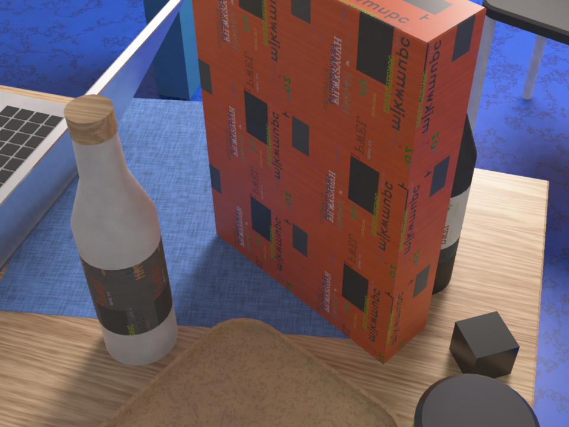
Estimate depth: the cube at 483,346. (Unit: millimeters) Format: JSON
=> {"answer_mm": 576}
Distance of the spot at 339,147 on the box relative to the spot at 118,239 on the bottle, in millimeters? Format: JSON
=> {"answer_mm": 160}
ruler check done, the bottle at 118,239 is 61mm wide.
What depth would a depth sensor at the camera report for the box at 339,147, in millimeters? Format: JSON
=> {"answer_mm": 534}
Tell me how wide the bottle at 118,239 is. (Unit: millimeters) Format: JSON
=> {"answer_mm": 61}
